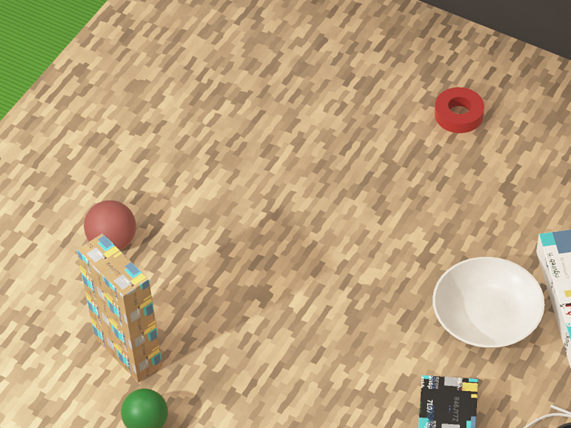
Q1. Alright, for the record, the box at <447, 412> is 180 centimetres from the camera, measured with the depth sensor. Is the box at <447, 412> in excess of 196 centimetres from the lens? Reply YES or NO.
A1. NO

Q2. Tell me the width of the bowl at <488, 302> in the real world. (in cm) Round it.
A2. 12 centimetres wide.

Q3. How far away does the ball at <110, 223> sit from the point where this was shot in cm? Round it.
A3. 190 centimetres.

